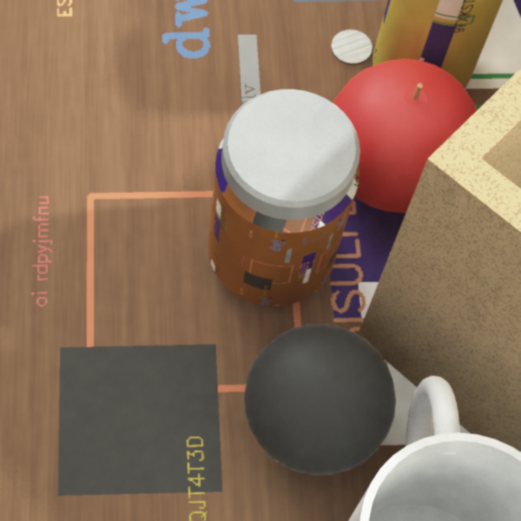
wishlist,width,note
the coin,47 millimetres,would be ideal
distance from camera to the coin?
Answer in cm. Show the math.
Physical size: about 2.2 cm
Endpoints: (331, 47), (372, 47)
Size in the image = 372 - 331 = 41 px
Focal length: about 1220 px
Distance = focal length * physical size / size in the image = 1220 * 2.2 / 41 = 65.5 cm
